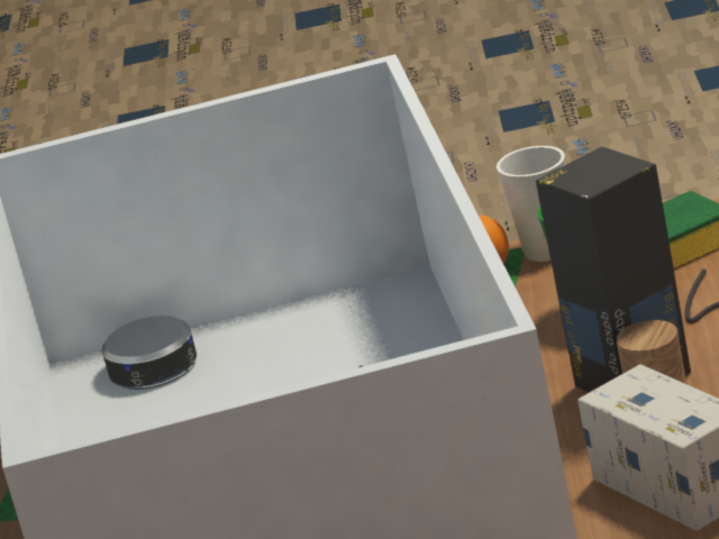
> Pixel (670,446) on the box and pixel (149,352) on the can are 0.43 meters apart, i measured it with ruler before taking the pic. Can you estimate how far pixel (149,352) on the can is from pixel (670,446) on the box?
0.43 meters
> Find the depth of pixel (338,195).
about 1.82 meters
